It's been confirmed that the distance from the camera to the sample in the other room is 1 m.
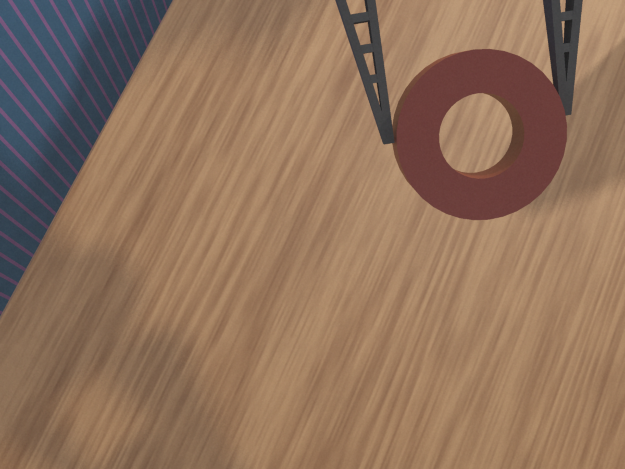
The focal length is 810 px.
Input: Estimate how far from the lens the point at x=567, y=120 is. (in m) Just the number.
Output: 0.506
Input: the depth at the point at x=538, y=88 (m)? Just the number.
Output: 0.302
